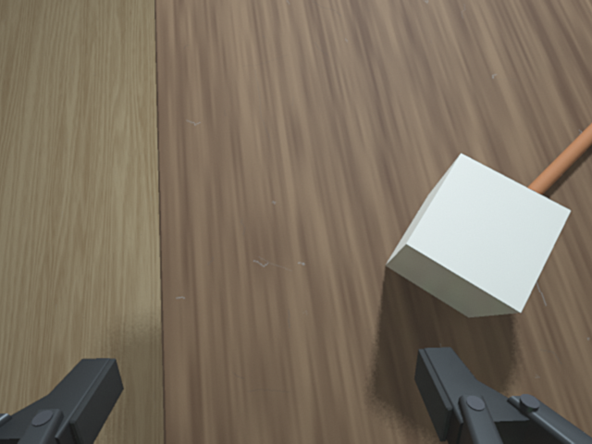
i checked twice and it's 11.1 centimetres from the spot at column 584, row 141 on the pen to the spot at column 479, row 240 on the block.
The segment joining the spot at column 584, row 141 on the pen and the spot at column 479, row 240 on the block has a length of 11.1 centimetres.
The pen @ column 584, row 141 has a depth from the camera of 18.4 centimetres.
